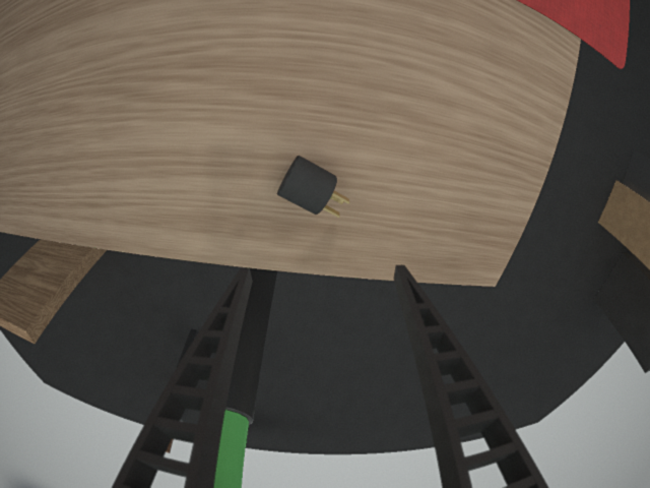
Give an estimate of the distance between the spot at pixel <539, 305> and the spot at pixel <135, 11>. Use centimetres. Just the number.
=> 235.6
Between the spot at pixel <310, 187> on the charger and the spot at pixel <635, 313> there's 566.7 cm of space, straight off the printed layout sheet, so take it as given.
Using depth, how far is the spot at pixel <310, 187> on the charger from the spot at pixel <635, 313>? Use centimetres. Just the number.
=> 566.7
